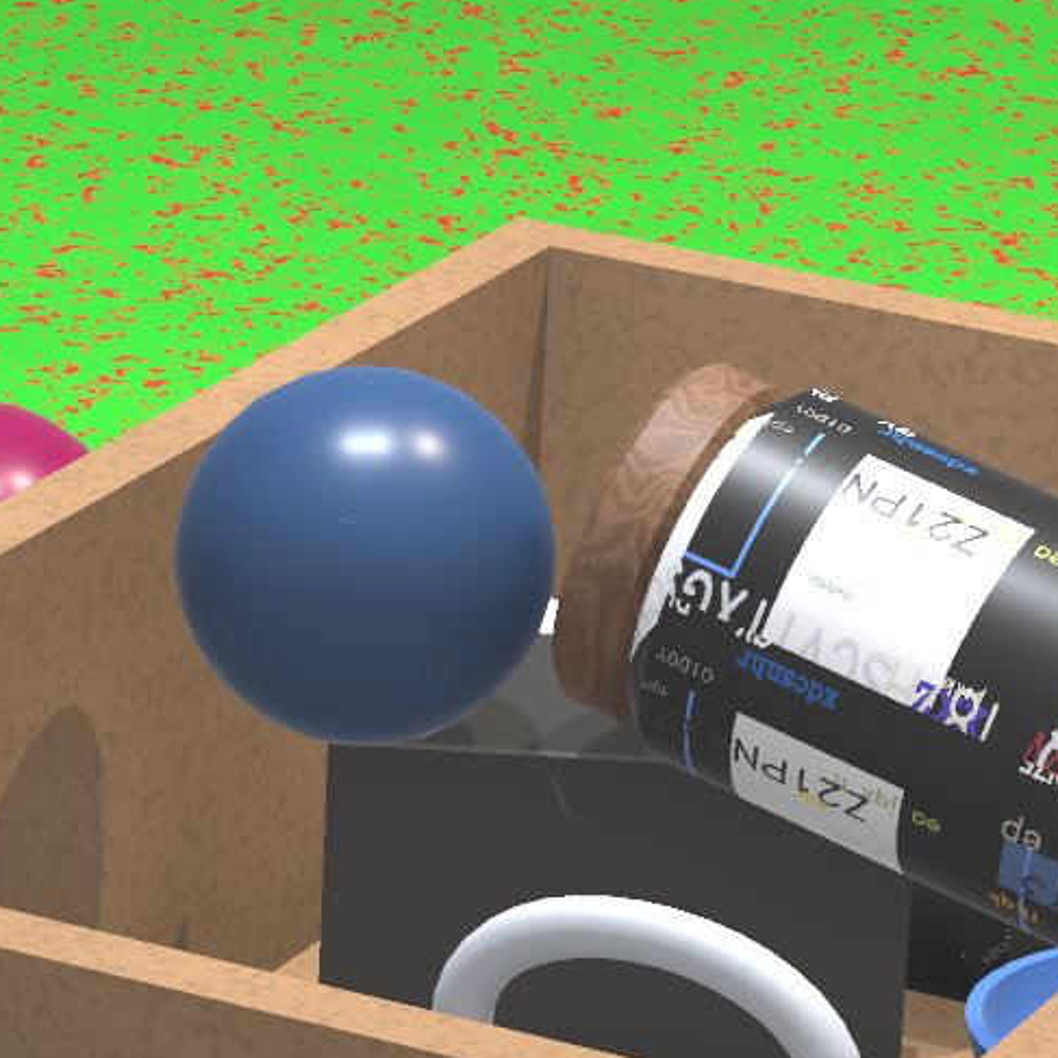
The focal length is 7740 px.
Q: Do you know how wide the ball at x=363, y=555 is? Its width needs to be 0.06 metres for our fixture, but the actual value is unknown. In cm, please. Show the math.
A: Distance from the camera ≈ 134.4 cm
Endpoints: (186, 496), (545, 616)
Size in the image = √((545 − 186)² + (616 − 496)²) = 379 px
Actual size = distance from the camera × size in the image ÷ focal length = 134.4 × 379 ÷ 7740 = 6.6 cm
